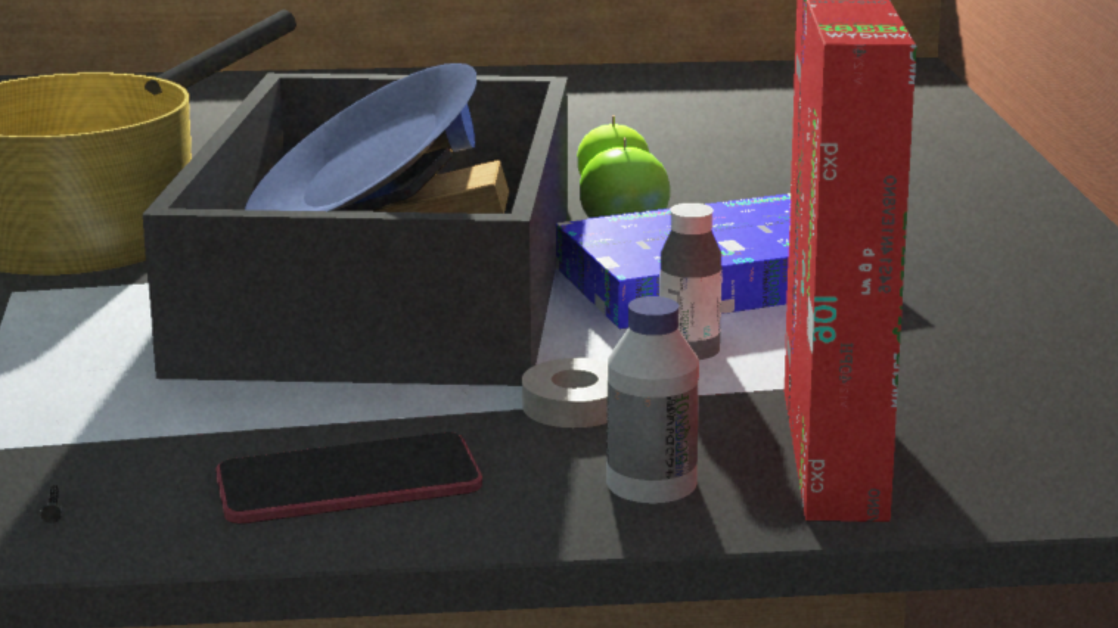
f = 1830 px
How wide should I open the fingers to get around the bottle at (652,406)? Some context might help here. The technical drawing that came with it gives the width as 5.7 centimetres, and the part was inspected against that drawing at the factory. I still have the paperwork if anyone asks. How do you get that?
Real size = 5.7 cm (your figure)
So the width is 5.7 cm.
